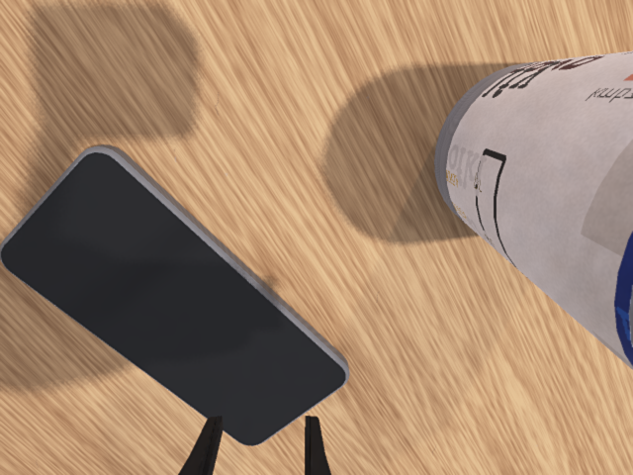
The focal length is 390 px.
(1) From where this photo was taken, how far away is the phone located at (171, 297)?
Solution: 6.6 in.
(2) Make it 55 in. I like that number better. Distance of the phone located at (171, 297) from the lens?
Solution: 6.6 in.
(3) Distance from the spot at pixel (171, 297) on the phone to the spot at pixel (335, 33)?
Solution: 4.9 in.
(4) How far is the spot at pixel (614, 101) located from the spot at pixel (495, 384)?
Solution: 6.5 in.
